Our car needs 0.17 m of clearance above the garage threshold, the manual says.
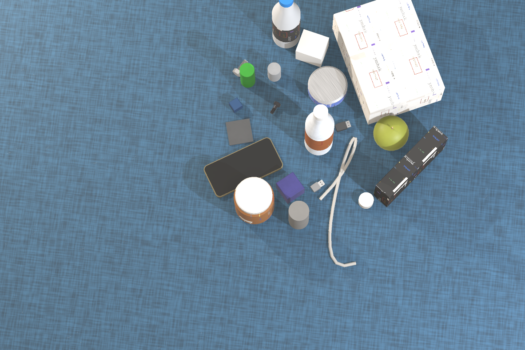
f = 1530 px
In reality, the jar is 0.08 m wide.
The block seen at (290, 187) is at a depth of 3.21 m.
